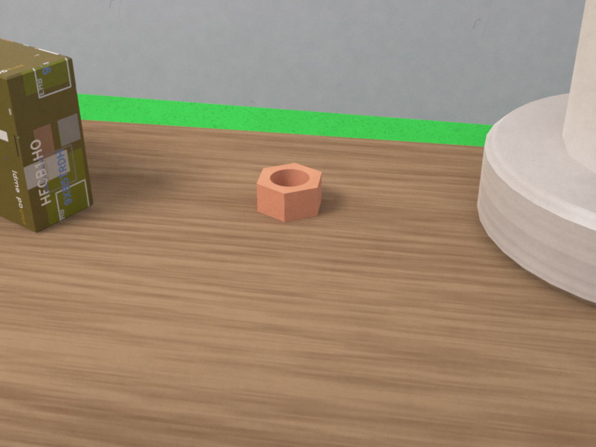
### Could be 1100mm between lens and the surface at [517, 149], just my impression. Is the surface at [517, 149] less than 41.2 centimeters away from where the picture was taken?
Yes

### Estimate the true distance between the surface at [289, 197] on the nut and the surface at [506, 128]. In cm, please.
Somewhere around 9.4 centimeters.

